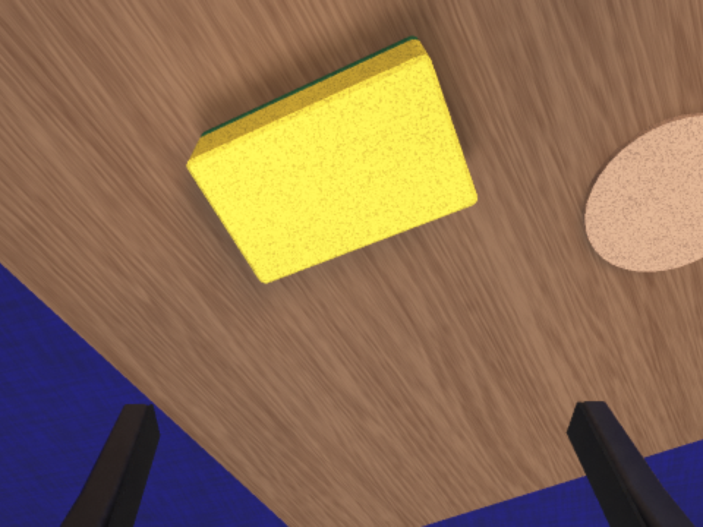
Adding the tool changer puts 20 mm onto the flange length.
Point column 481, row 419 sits 399 mm from the camera.
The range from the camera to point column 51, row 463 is 412 mm.
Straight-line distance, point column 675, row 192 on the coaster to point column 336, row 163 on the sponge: 182 mm.
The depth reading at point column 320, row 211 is 259 mm.
